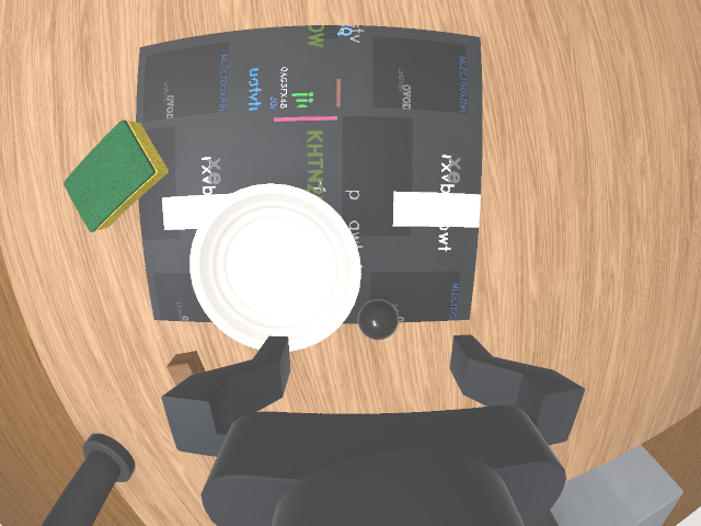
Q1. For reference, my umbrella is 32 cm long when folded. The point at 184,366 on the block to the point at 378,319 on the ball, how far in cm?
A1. 21.2

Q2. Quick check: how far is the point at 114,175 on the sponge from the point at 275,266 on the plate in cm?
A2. 18.4

